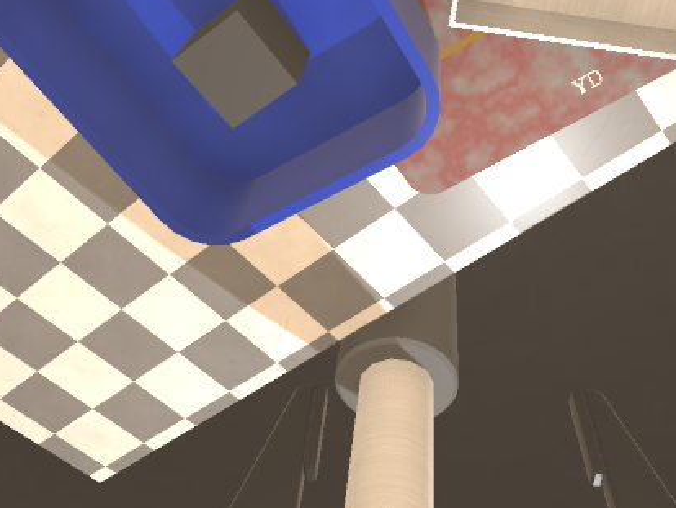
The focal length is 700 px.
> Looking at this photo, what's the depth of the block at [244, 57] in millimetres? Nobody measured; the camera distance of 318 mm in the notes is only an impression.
roughly 348 mm
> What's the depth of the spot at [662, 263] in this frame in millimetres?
roughly 1268 mm
